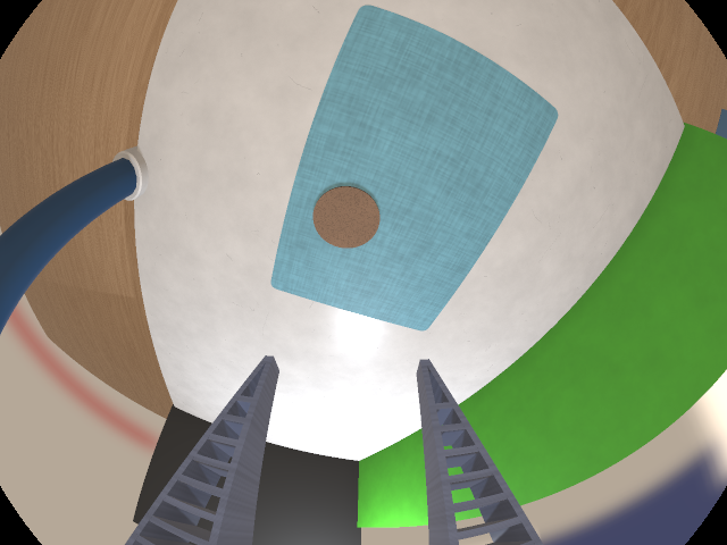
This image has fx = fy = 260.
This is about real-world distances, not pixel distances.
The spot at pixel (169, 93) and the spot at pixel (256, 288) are 361 millimetres apart.
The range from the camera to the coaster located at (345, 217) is 358 millimetres.
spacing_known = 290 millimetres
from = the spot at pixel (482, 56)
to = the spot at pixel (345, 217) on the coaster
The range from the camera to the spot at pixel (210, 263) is 408 millimetres.
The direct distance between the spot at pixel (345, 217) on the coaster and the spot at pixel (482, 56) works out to 290 millimetres.
